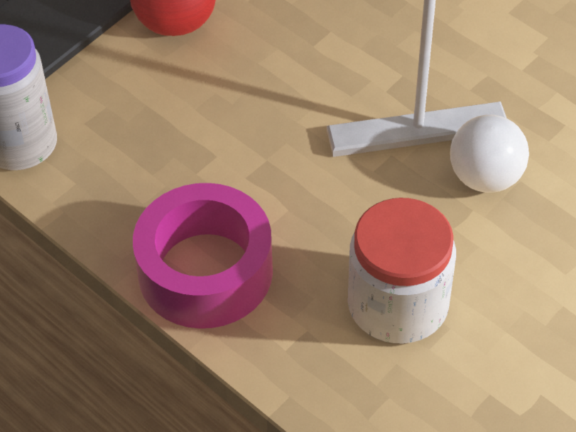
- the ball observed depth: 1167 mm.
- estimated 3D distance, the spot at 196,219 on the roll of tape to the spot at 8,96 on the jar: 185 mm.
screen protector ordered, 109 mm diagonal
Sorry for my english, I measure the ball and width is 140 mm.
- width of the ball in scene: 140 mm.
